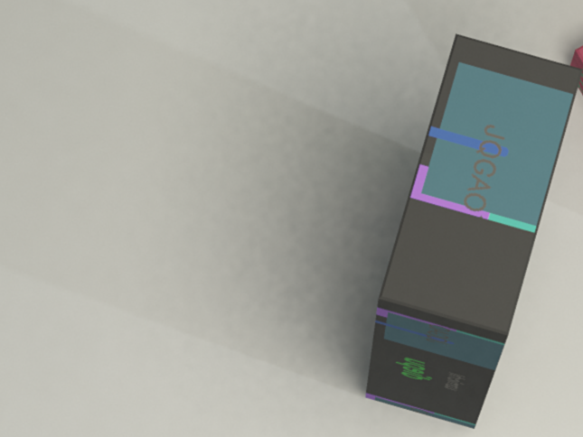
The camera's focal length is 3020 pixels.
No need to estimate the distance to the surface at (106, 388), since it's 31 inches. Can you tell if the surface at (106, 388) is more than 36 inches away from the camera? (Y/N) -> N
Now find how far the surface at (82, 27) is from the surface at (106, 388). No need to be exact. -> Approx. 4 inches
